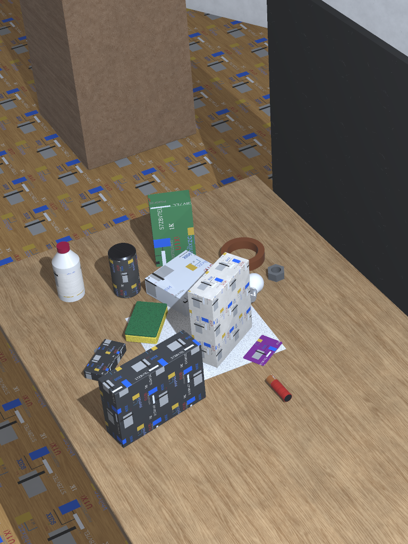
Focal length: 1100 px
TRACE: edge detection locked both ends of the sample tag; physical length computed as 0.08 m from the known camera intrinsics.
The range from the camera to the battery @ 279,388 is 2.32 m.
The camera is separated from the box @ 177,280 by 2.57 m.
